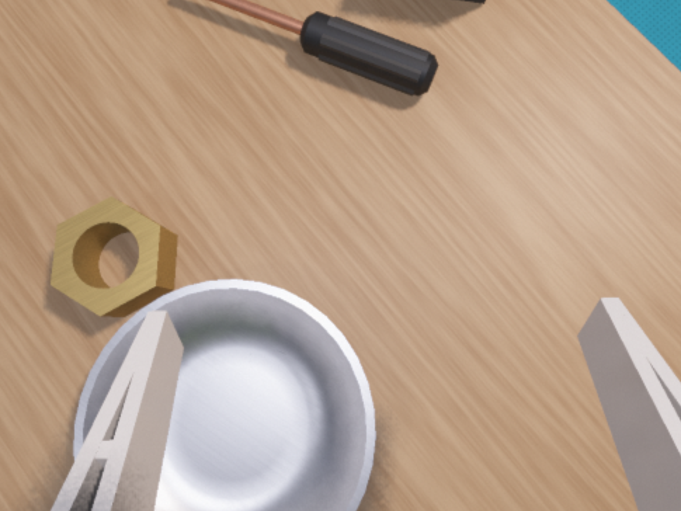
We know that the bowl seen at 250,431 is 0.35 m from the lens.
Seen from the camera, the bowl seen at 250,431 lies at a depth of 0.35 m.
